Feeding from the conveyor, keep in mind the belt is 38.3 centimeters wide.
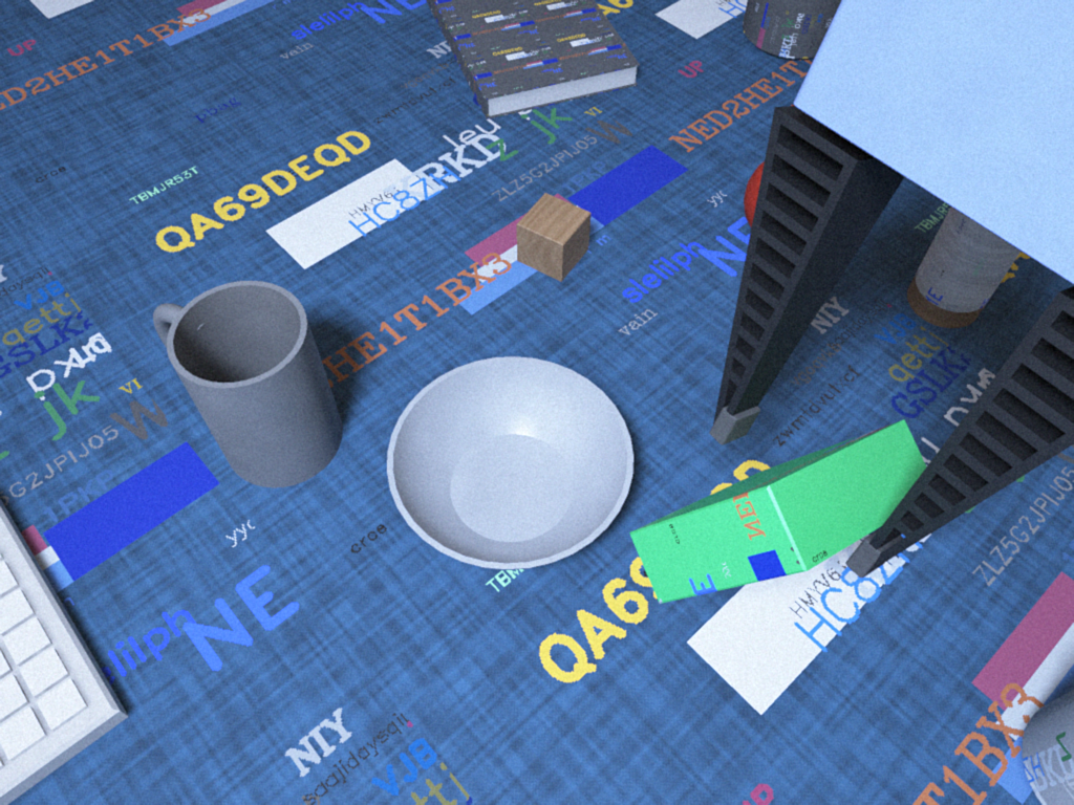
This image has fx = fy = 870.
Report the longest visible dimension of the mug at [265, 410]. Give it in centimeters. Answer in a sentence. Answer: The span of the mug at [265, 410] along its longest direction is 11 centimeters.
